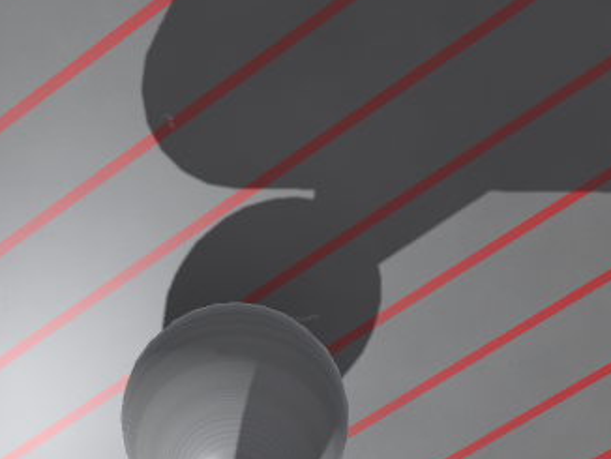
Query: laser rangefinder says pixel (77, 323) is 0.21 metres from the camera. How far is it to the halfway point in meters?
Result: 0.105 metres
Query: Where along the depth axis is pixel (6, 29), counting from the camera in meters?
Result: Approximately 0.188 metres
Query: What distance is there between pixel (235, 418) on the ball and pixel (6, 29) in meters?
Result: Approximately 0.113 metres
